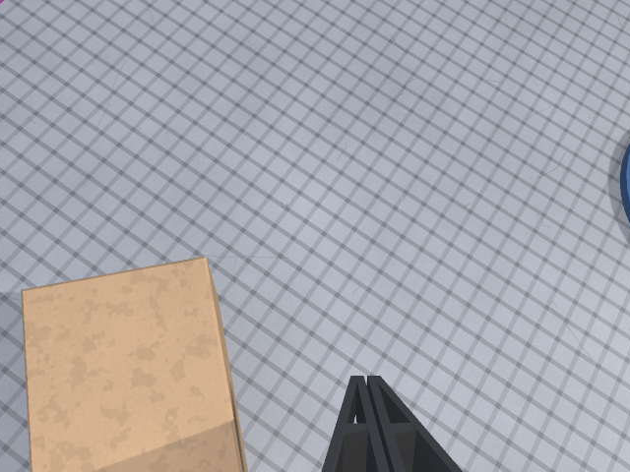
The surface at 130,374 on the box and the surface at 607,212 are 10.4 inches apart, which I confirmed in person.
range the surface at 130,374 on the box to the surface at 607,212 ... 10.4 inches
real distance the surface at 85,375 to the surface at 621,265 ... 10.6 inches
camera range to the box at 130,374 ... 6 inches
